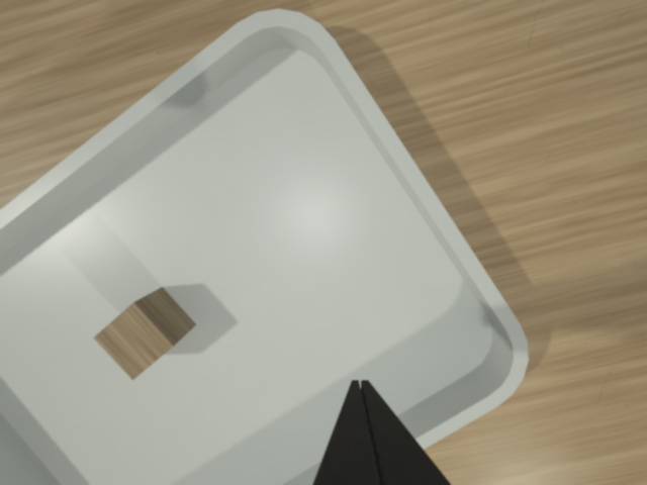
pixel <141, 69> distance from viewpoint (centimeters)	17.3
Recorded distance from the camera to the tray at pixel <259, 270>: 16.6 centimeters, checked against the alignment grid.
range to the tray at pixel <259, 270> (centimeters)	16.6
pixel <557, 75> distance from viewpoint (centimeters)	15.2
